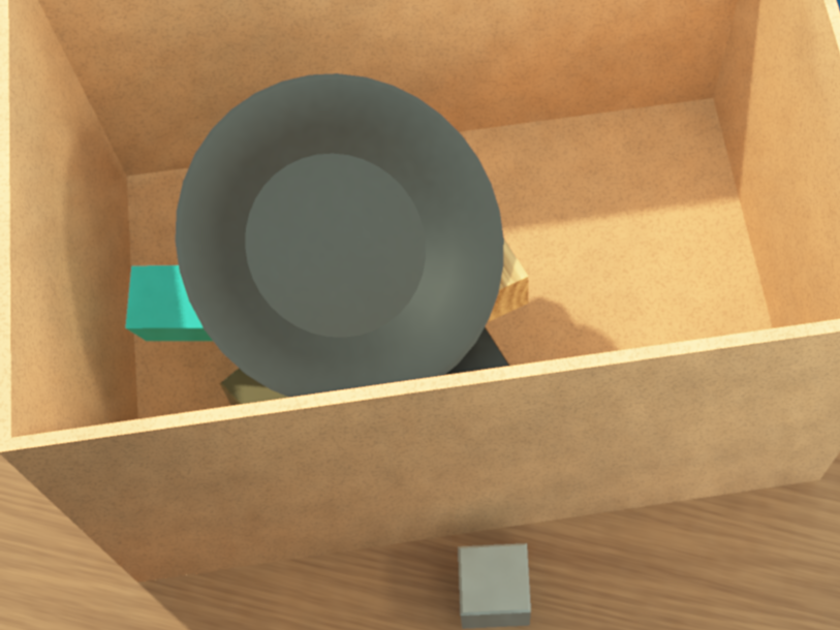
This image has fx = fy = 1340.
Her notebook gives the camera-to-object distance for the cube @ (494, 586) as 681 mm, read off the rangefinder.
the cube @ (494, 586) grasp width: 35 mm
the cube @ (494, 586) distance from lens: 681 mm
